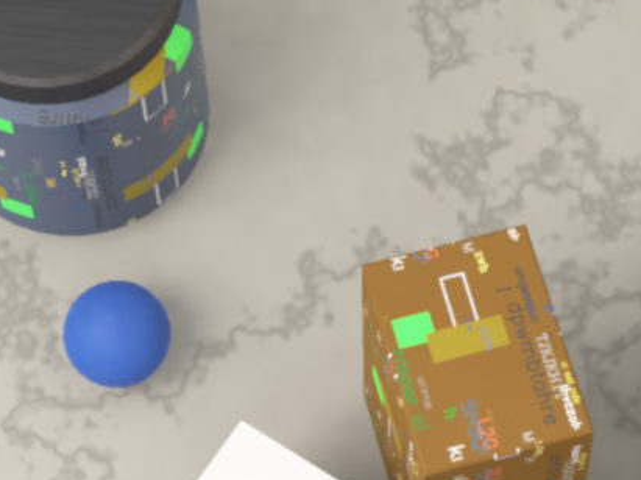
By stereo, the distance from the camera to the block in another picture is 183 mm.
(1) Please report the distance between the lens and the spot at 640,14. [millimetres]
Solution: 993
